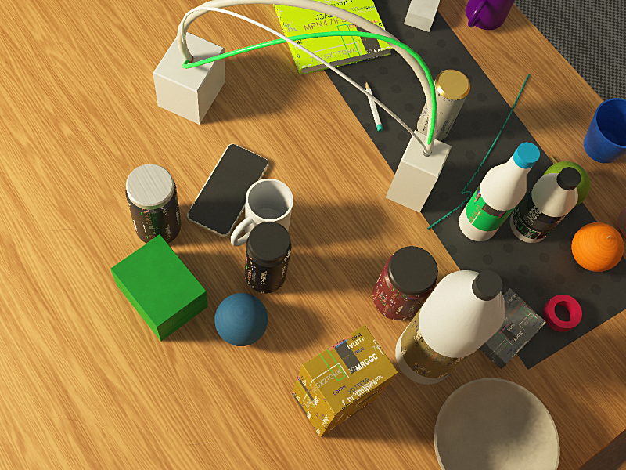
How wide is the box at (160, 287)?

around 5 in

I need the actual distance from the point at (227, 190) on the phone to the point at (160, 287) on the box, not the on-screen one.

around 8 in

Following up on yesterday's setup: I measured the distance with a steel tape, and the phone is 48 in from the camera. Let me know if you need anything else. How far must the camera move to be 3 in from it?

45 in

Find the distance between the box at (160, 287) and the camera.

around 43 in

